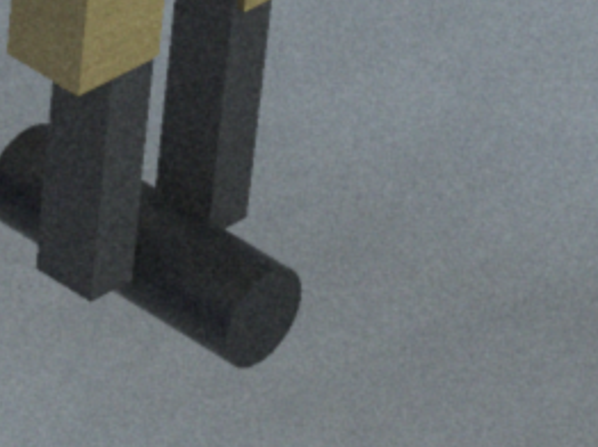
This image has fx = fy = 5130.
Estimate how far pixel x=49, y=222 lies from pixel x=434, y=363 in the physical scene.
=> 36.2 cm
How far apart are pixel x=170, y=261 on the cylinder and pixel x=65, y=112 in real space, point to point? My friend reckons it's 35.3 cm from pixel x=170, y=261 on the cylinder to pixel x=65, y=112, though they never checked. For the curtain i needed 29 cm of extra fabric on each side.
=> 3.8 cm
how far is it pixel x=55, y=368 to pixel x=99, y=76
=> 48.7 cm
